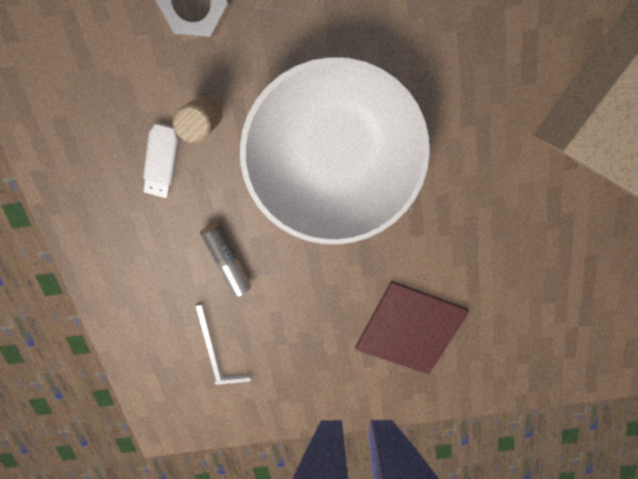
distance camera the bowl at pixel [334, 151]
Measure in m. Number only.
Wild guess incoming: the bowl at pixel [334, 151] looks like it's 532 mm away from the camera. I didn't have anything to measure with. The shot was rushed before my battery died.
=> 0.28
